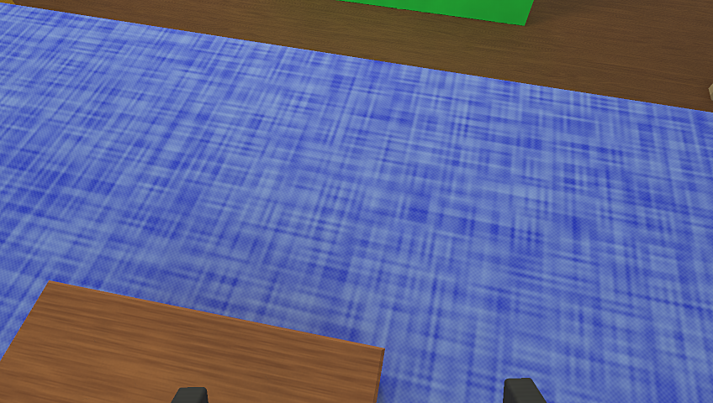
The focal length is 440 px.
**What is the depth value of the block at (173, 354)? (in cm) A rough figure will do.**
about 15 cm

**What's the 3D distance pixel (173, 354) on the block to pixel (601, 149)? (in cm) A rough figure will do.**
about 26 cm

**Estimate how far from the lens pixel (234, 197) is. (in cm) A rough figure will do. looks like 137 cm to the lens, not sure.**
about 25 cm

